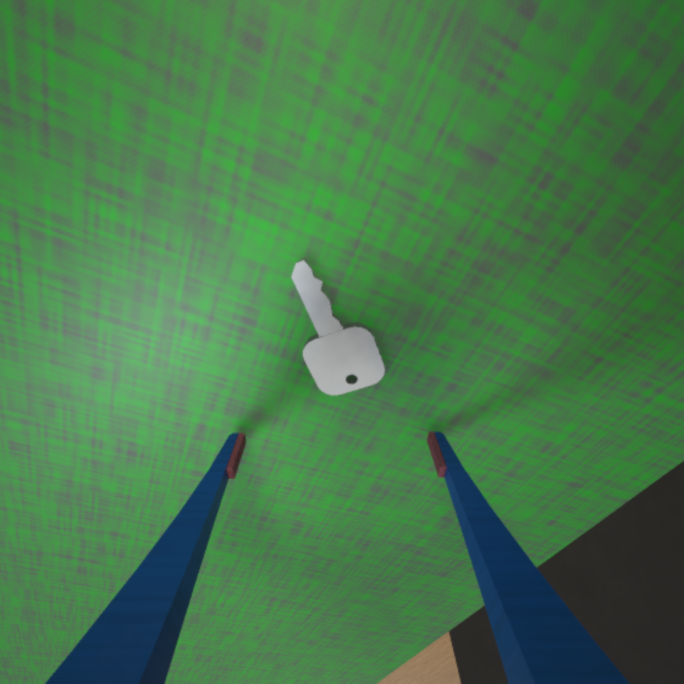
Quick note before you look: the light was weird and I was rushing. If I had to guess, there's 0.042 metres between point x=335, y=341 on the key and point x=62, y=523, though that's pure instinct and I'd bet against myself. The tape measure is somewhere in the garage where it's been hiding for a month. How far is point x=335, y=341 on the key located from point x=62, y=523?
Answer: Approx. 0.158 metres.
